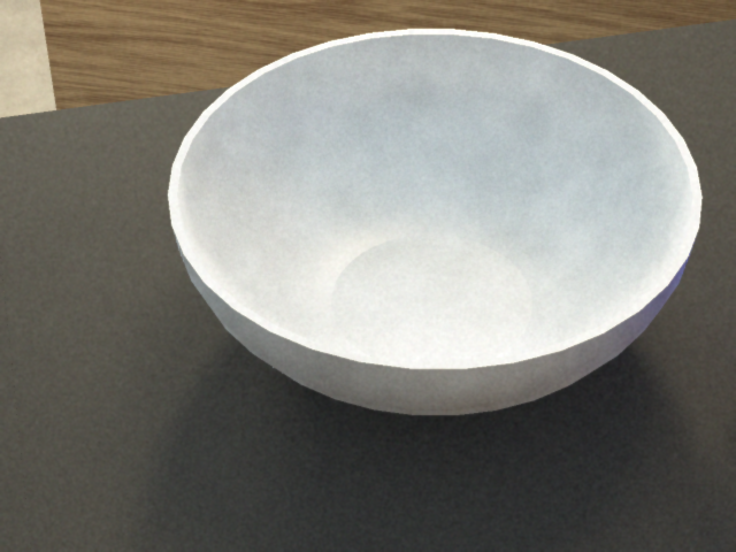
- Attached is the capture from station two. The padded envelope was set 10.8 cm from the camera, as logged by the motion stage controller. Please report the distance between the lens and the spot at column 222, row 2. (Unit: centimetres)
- 134.3 cm.
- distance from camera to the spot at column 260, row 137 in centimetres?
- 67.8 cm.
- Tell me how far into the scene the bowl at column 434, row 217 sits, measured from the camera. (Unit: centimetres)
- 69.3 cm.
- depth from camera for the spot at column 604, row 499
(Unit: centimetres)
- 59.7 cm.
